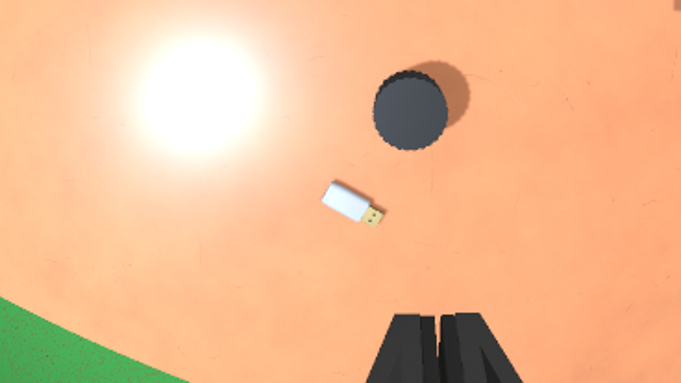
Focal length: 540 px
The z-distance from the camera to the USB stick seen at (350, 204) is 14.4 in.
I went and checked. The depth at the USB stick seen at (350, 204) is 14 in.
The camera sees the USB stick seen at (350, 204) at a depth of 14 in.
